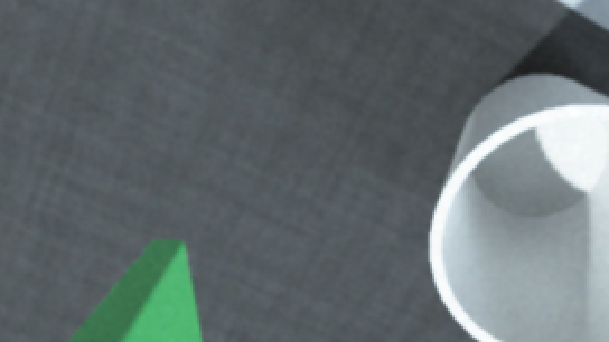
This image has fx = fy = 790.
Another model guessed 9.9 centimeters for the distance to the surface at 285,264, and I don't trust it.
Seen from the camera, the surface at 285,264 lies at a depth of 32.7 centimeters.
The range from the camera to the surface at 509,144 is 29.1 centimeters.
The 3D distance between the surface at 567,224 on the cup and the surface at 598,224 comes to 1.5 centimeters.
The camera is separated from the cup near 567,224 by 28.9 centimeters.
